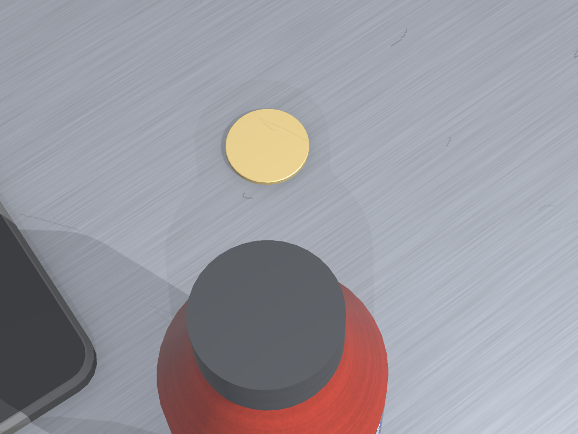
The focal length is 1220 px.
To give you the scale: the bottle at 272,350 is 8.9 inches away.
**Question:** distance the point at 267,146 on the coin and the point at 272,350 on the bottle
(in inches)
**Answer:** 5.8

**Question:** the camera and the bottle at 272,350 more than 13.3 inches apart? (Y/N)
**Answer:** N

